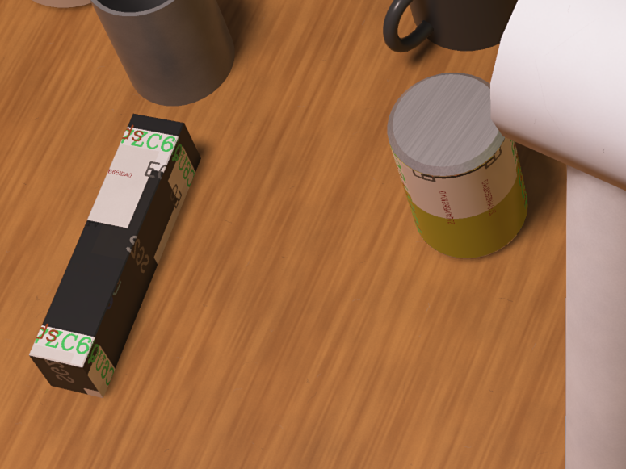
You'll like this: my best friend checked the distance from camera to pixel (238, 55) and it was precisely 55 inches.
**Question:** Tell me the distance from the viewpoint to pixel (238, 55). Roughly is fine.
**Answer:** 55 inches.

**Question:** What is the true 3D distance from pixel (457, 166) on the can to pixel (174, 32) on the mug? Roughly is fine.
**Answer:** Approximately 9 inches.

